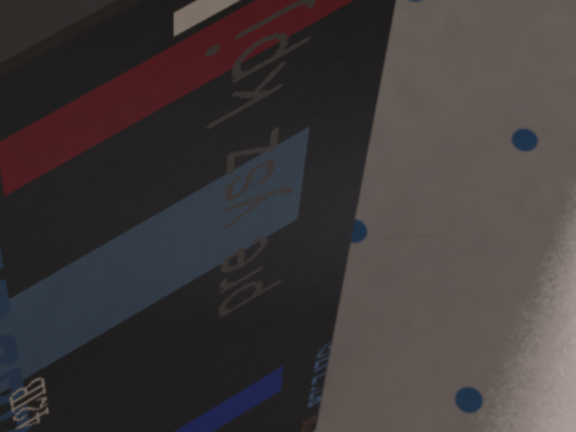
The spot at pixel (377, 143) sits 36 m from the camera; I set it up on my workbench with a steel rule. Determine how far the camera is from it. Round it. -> About 36 centimeters, going by the photo. Is 36 m a typo?
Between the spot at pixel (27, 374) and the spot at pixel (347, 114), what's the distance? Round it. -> 5 centimeters
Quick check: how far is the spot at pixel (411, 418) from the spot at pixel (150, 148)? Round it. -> 14 centimeters
